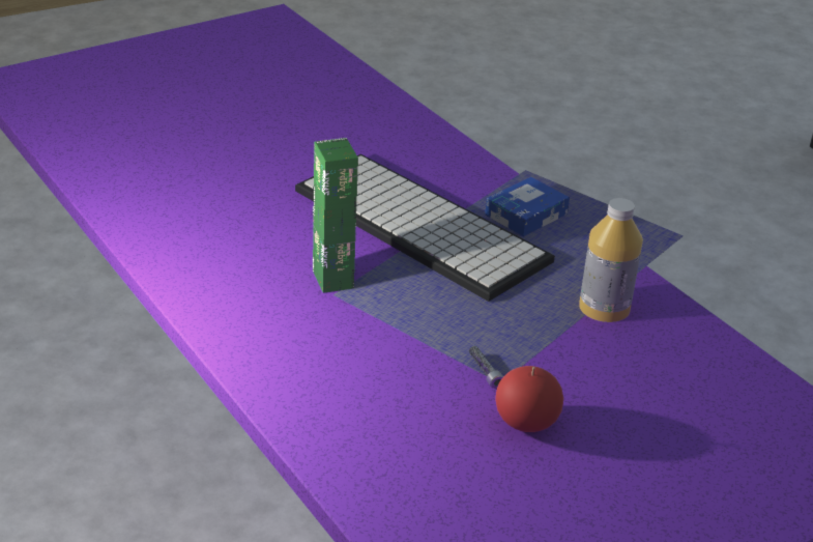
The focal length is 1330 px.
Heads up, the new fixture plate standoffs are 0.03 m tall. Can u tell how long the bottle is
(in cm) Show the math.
Distance from the camera ≈ 159.7 cm
Edge pixels: (601, 320), (623, 198)
Size in the image = √((623 − 601)² + (320 − 198)²) = 124 px
Real size = distance from the camera × size in the image / focal length = 159.7 × 124 / 1330 = 14.9 cm
